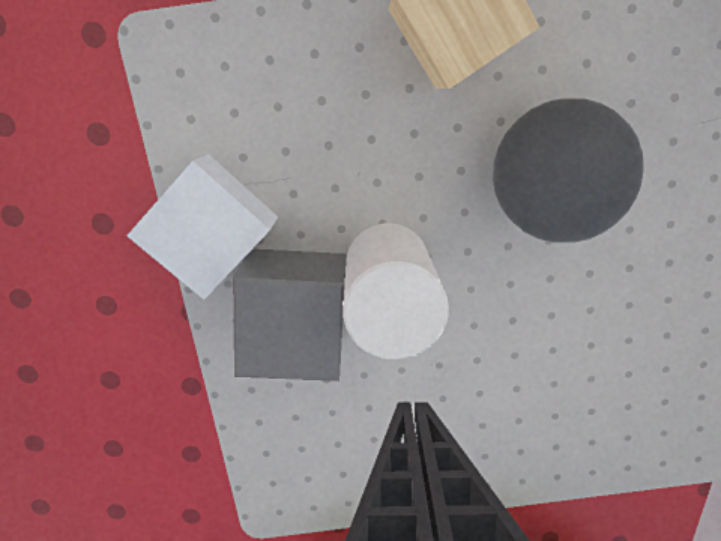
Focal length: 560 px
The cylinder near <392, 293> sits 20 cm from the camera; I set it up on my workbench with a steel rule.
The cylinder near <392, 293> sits 20 cm from the camera.
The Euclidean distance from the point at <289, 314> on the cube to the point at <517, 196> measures 9.9 cm.
